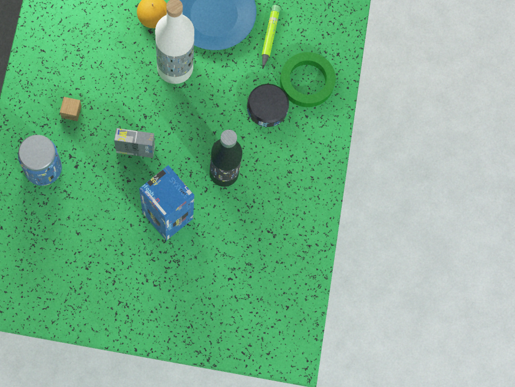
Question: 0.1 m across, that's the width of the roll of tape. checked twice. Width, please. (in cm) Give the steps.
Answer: Physical size = 10.0 cm (as stated)
So the width is 10.0 cm.
